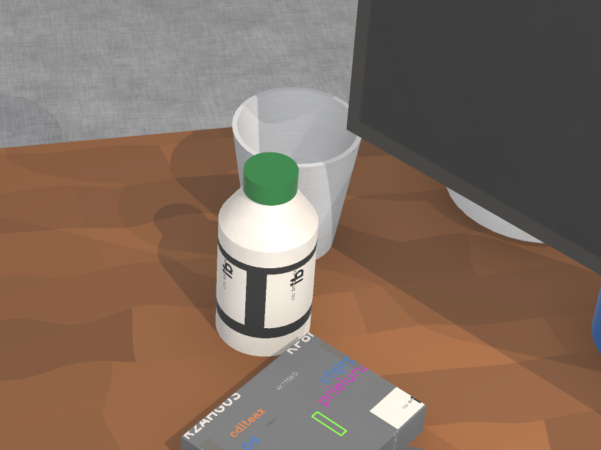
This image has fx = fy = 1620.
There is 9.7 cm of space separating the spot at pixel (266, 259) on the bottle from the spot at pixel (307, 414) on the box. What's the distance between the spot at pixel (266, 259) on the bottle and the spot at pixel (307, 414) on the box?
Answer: 9.7 cm
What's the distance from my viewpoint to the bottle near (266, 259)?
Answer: 98.9 cm
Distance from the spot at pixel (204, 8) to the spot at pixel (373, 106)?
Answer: 191 cm
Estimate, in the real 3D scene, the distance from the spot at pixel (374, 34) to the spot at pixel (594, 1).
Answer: 15.9 cm
